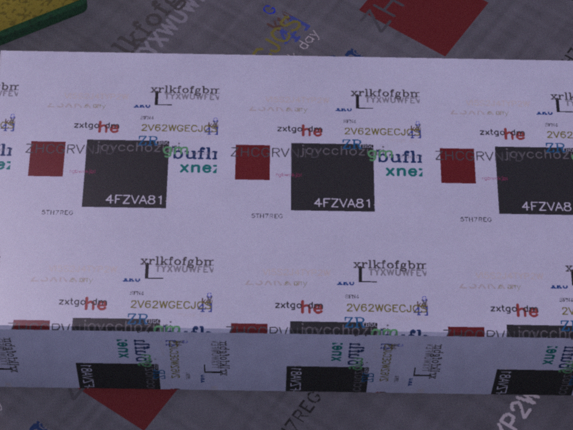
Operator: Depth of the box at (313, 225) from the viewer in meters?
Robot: 0.51
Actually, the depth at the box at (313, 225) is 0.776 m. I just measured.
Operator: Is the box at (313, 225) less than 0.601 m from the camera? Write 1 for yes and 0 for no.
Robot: 0
